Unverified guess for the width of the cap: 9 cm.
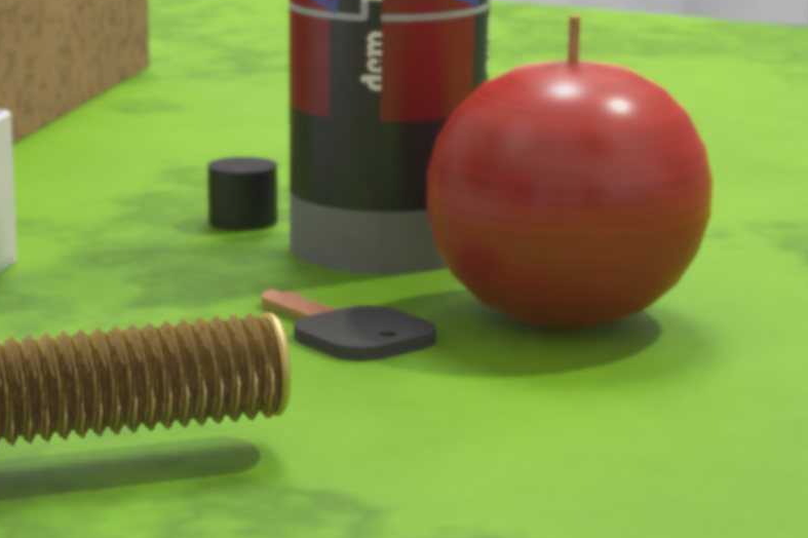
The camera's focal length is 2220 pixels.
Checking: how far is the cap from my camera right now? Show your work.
Physical size ≈ 1.8 cm
Opposite edges: (207, 193), (277, 193)
Size in the image = 277 - 207 = 70 px
Depth = focal length * physical size / size in the image = 2220 * 1.8 / 70 = 57.1 cm
